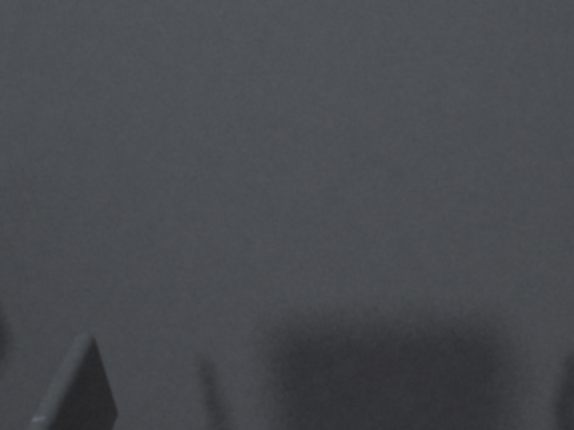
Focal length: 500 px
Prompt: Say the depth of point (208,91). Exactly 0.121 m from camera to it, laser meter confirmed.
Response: 0.121 m

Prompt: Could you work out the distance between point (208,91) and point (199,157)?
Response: 0.018 m

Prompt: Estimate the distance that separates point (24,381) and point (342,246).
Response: 0.121 m

